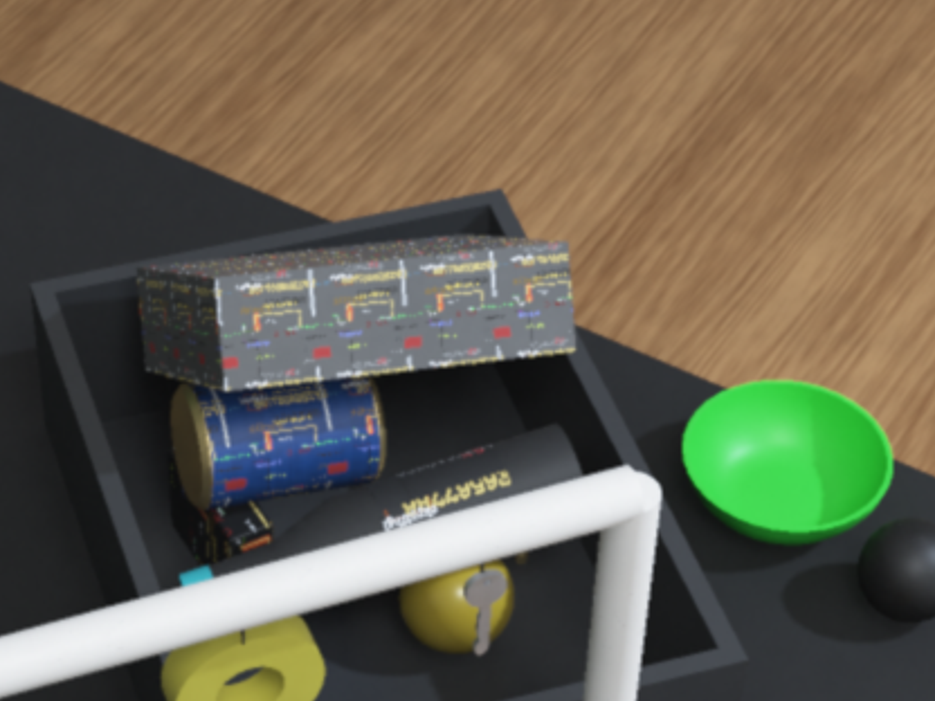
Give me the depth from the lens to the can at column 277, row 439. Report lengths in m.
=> Approximately 1.65 metres
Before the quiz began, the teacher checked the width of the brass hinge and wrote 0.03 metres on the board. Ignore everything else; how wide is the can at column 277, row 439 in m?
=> Approximately 0.06 metres
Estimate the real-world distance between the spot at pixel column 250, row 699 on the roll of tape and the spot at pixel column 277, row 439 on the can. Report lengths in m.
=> Approximately 0.39 metres
